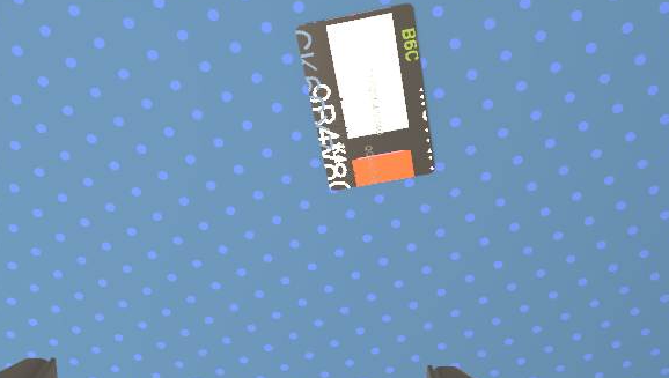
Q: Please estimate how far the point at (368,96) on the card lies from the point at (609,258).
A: 16.2cm or so.
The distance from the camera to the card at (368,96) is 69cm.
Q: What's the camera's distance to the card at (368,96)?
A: You said it's 69cm.
